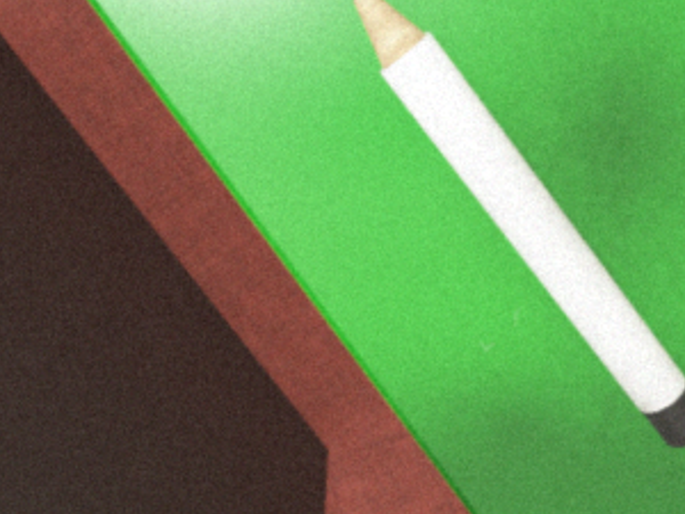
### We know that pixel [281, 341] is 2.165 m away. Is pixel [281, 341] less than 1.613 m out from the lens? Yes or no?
No.

